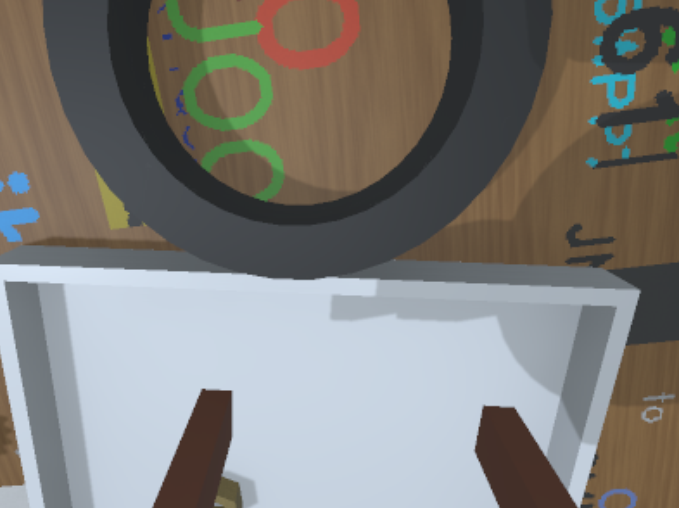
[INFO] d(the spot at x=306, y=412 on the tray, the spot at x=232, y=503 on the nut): 3.8 centimetres
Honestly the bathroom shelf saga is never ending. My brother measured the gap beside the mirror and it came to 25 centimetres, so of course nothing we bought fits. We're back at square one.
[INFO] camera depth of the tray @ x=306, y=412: 14.8 centimetres
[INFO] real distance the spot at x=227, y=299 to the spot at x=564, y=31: 11 centimetres
